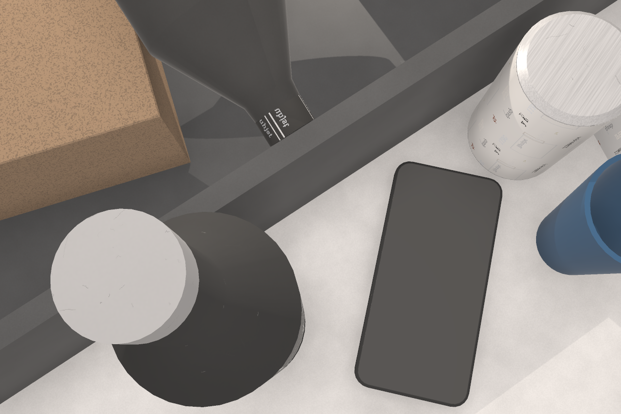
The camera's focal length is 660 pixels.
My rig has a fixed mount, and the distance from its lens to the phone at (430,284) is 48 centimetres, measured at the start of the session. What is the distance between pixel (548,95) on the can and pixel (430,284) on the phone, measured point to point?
16.6 centimetres
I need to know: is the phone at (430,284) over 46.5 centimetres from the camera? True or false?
True
